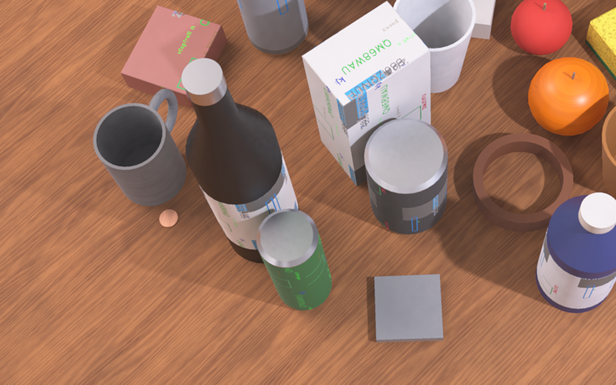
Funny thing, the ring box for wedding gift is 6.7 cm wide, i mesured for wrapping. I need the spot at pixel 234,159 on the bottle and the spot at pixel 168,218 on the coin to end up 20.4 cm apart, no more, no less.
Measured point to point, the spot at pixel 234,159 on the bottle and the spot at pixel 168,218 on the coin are 23.9 cm apart.
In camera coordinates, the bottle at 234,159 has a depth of 80.5 cm.
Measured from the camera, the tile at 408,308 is 95.1 cm away.
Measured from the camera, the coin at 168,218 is 102.3 cm away.
